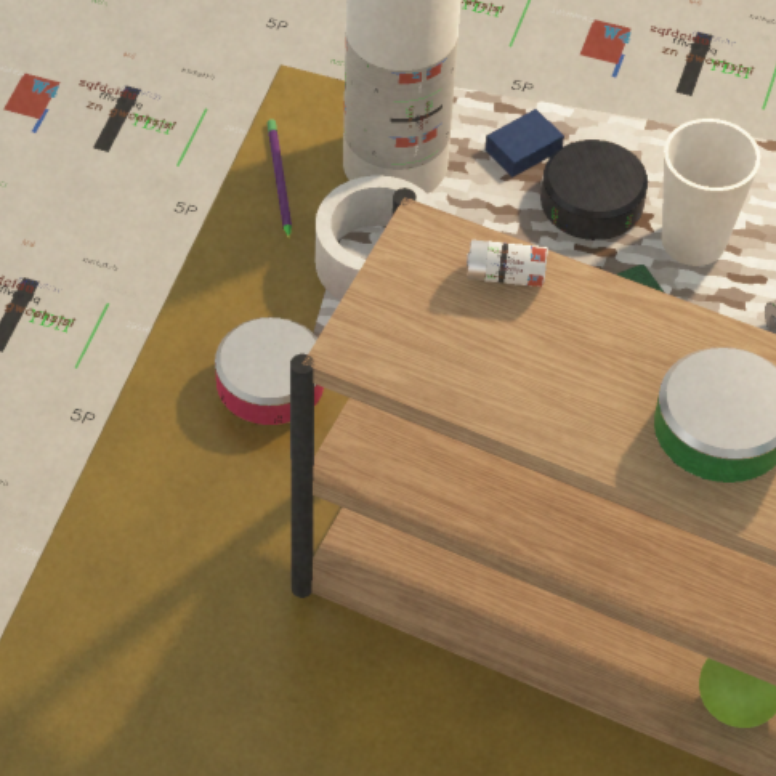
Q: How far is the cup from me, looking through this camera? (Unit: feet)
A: 6 ft
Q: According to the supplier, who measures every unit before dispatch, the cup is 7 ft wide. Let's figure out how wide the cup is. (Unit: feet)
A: That 7 ft doesn't fit this picture. I'd estimate 0.2 ft.
